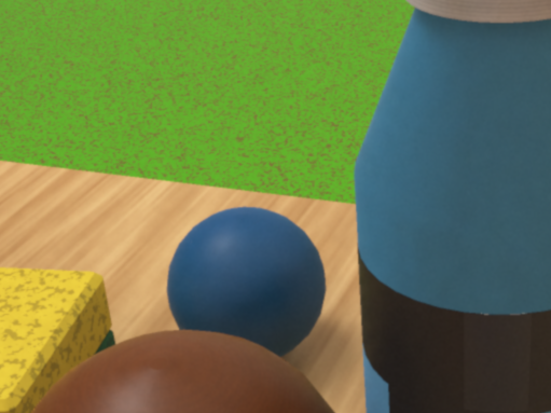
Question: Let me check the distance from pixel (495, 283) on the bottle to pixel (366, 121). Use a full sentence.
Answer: As the crow flies, pixel (495, 283) on the bottle to pixel (366, 121) is 2029 millimetres.

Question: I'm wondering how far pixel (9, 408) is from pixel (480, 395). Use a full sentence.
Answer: Measured point to point, pixel (480, 395) and pixel (9, 408) are 126 millimetres apart.

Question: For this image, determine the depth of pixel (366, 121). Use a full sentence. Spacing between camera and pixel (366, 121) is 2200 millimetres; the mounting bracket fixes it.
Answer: The scene depth at pixel (366, 121) is 2200 millimetres.

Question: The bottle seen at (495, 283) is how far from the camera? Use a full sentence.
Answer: The bottle seen at (495, 283) is at a depth of 164 millimetres.

